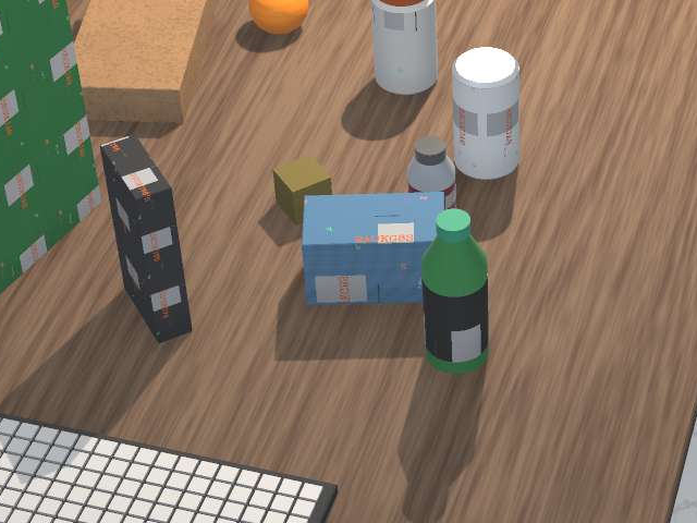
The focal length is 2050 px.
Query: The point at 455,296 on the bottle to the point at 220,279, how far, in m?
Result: 0.28
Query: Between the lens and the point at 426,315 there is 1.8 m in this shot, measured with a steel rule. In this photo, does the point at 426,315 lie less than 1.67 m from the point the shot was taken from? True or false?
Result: False
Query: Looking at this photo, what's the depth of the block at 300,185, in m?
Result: 1.97
